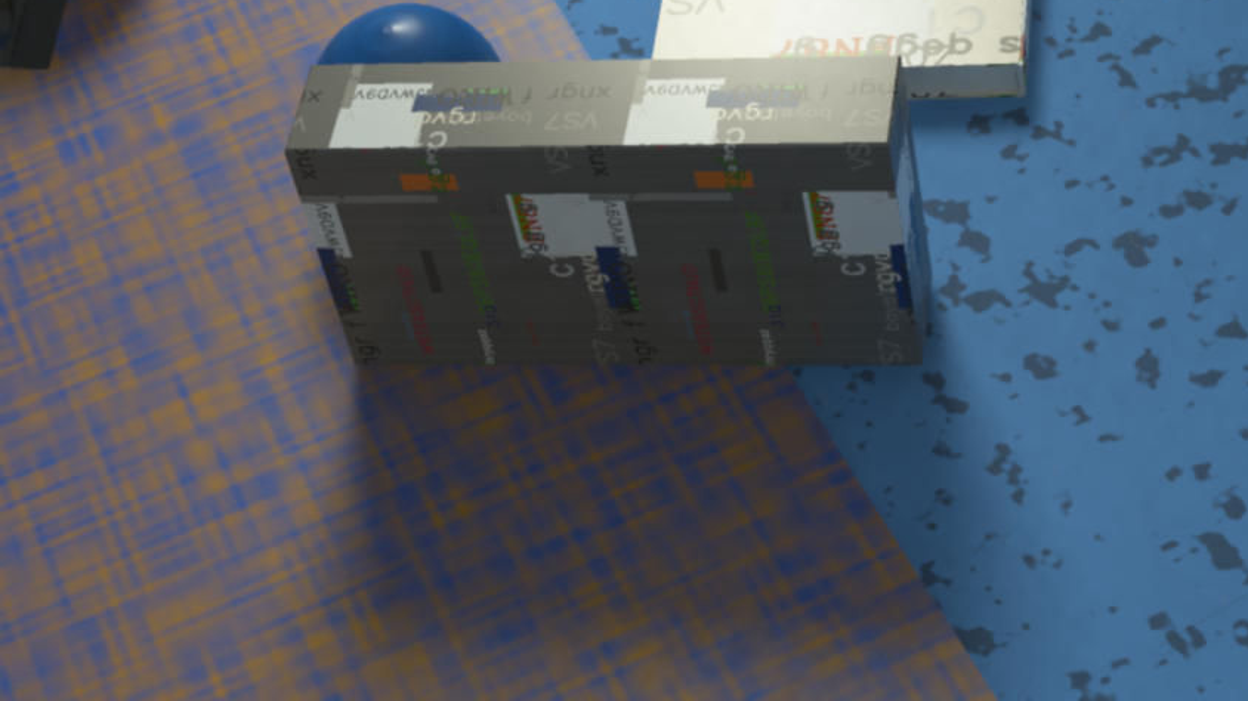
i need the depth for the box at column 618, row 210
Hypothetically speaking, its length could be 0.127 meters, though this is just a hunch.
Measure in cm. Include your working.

Real span ≈ 18.8 cm
Opposite edges: (306, 219), (921, 209)
Apparent span = √((921 - 306)² + (219 - 209)²) = 615 px
Focal length ≈ 3270 px
Distance from the camera = focal length · real span / apparent span = 3270 · 18.8 / 615 = 100.0 cm
